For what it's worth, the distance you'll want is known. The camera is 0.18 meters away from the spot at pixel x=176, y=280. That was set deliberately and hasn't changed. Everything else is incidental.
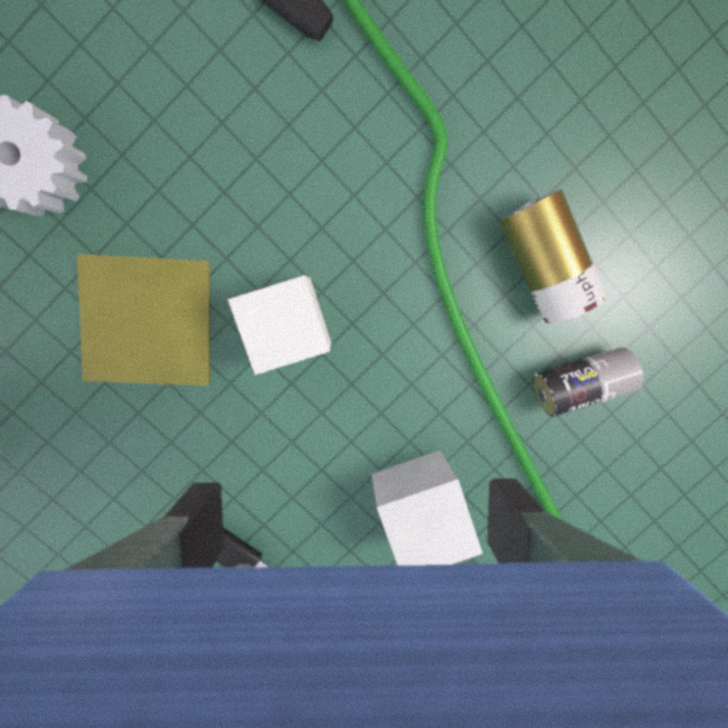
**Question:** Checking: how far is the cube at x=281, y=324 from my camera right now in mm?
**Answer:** 160

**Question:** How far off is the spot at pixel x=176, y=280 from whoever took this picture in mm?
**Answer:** 180

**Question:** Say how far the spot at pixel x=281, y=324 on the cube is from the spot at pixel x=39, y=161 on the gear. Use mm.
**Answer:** 101

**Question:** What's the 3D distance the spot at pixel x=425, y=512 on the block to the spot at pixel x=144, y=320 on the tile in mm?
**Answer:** 132

